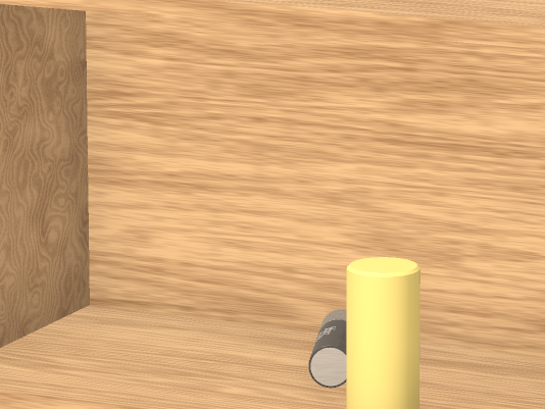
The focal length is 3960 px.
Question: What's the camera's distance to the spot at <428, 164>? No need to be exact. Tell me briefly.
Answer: 1.9 m or so.

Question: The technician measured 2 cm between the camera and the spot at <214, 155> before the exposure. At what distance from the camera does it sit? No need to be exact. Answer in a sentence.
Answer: That 2 cm doesn't fit this picture. I'd estimate 2 m.

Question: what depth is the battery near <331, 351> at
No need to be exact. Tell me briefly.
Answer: 1.9 m or so.

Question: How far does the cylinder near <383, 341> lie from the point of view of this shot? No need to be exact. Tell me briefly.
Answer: 1.8 m from the camera.

